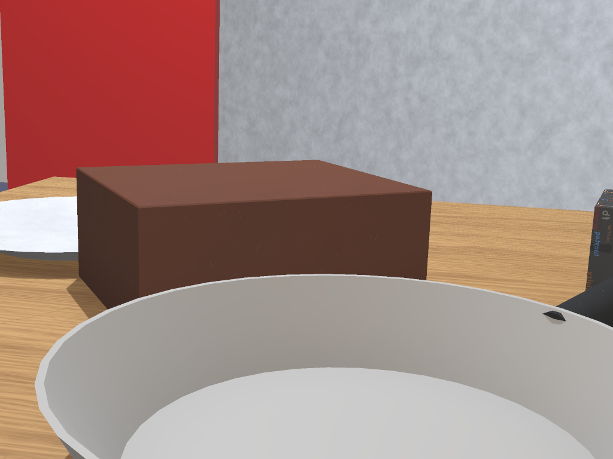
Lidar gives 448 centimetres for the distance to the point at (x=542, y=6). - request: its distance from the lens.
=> 448 centimetres
